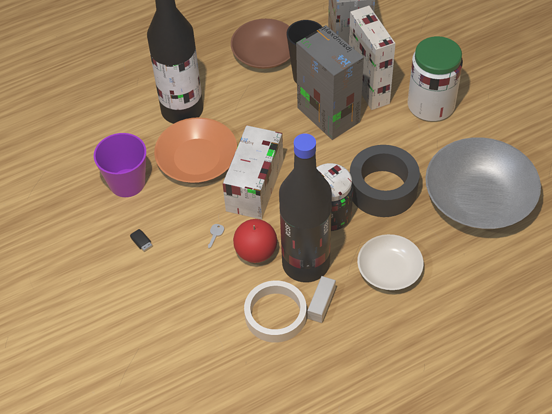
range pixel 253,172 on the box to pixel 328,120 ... 0.2 m
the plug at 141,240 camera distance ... 1.6 m
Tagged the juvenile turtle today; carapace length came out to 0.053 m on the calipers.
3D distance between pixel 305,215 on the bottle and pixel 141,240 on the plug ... 0.3 m
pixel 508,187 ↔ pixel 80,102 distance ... 0.8 m
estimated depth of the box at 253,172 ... 1.6 m
